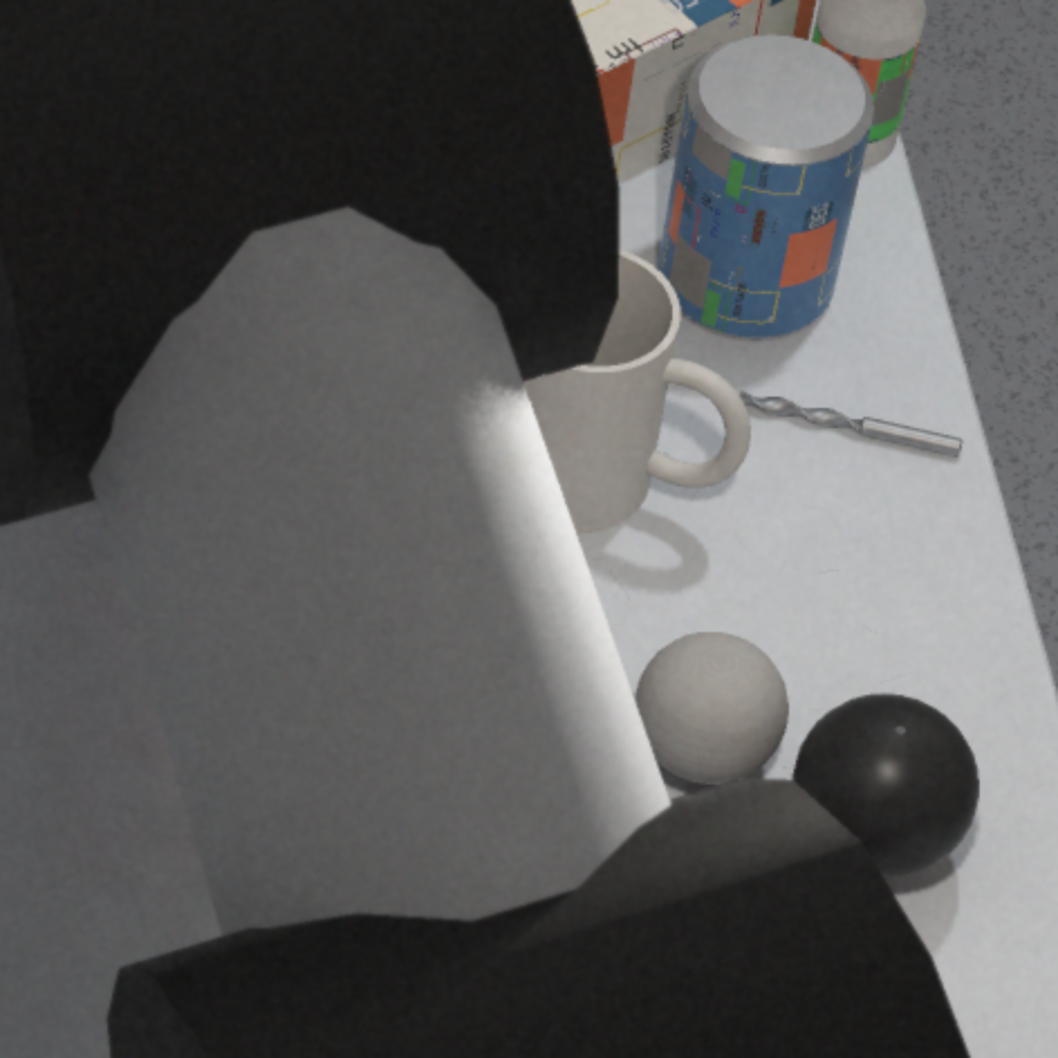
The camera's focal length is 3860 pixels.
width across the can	0.07 m.
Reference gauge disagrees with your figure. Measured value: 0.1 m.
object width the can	0.1 m.
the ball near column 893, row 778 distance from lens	1.88 m.
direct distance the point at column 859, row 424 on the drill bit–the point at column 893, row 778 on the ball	0.31 m.
